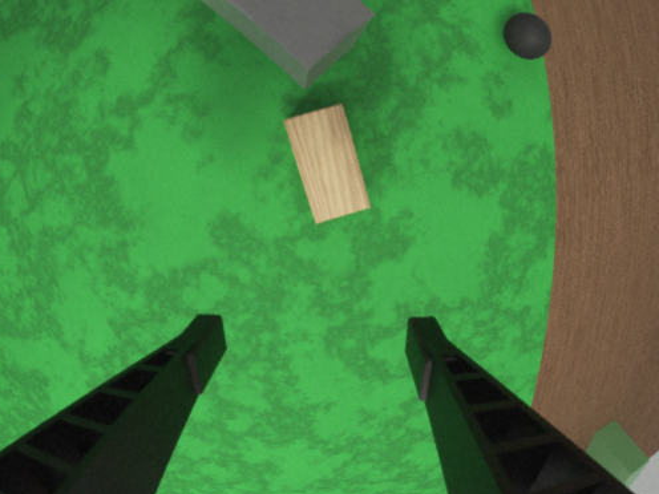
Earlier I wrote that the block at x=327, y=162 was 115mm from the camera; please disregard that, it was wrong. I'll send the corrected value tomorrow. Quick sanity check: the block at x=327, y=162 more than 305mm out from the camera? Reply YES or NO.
NO
